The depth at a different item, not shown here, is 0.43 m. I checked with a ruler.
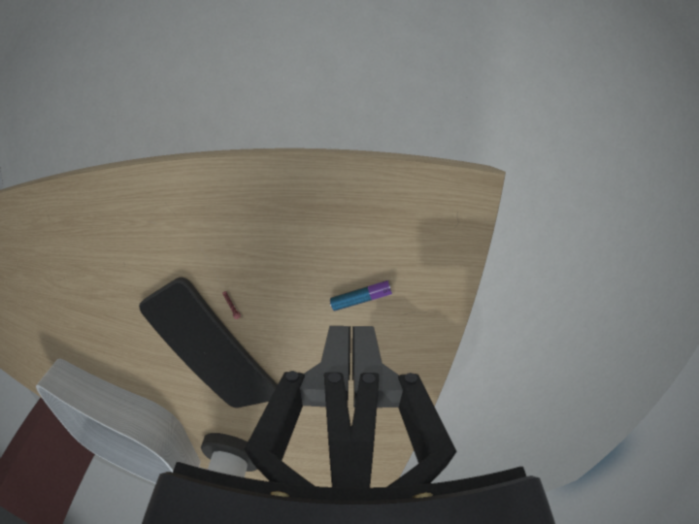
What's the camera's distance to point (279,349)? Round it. 0.24 m from the camera.
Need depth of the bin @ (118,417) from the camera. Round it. Close to 0.25 m.
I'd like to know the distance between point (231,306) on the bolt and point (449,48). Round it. My estimate is 0.98 m.
